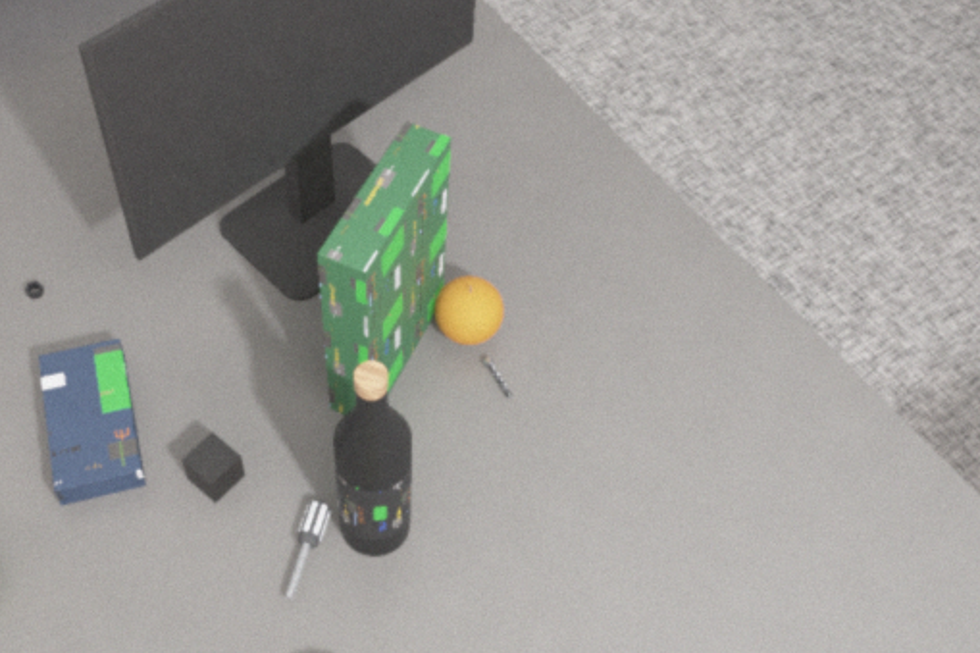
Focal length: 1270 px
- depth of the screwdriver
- 4.4 feet
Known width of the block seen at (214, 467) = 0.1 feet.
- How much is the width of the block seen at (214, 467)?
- 0.1 feet
